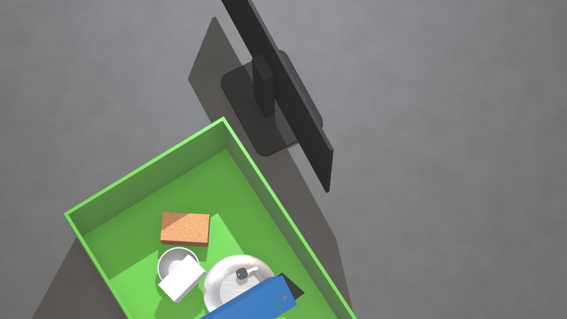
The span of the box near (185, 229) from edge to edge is 0.07 m.
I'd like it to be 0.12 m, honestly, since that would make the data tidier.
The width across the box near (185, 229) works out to 0.07 m.
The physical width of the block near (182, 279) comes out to 0.06 m.
